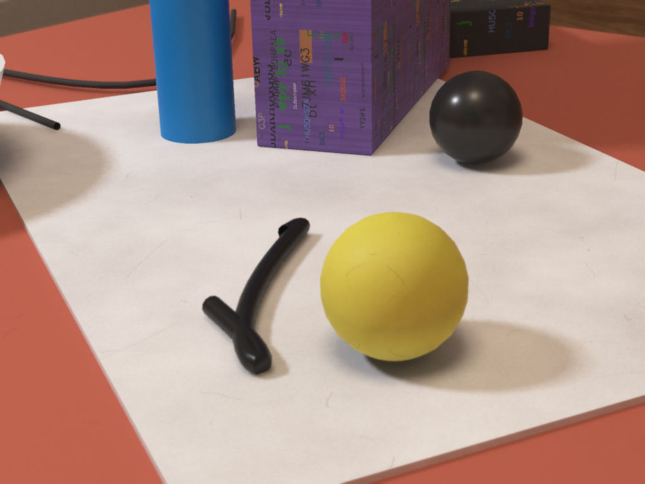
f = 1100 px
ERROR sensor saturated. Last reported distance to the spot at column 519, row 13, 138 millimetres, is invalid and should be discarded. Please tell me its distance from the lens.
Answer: 660 millimetres
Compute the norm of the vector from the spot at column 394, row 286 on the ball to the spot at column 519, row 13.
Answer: 406 millimetres
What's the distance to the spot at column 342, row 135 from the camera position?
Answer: 490 millimetres
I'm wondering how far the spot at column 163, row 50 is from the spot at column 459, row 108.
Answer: 140 millimetres
